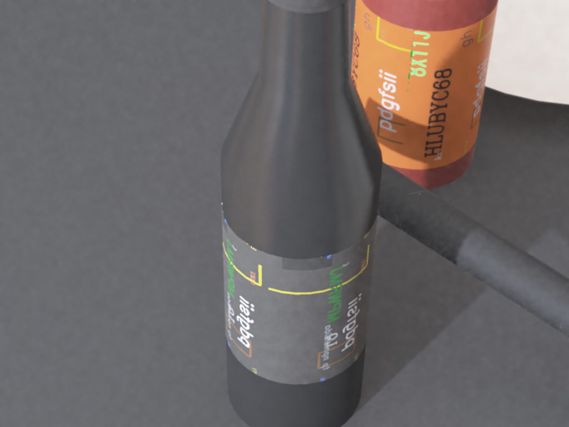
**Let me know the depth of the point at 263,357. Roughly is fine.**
0.51 metres.

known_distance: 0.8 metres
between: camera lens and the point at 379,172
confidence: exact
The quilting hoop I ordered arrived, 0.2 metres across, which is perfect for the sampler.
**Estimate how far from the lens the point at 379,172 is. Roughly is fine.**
0.8 metres.

